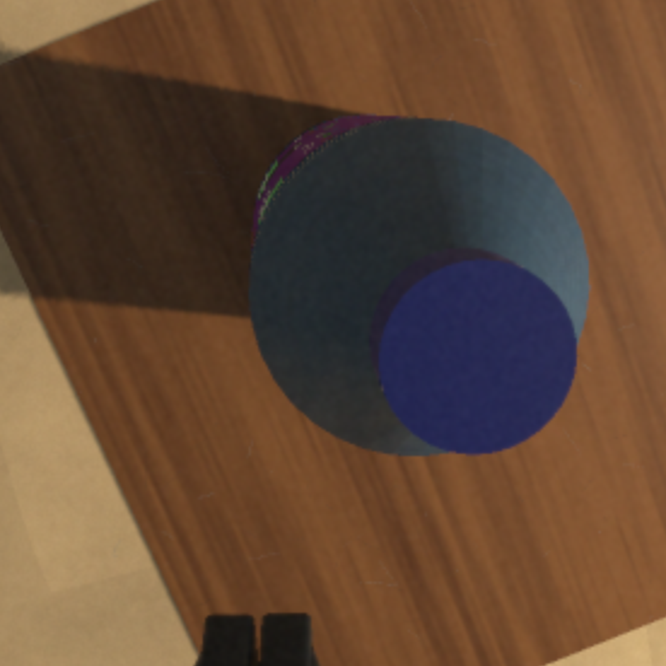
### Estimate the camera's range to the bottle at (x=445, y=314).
approximately 147 millimeters

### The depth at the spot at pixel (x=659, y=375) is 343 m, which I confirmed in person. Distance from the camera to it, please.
Roughly 343 millimeters. The 343 m figure must have the wrong number or unit.

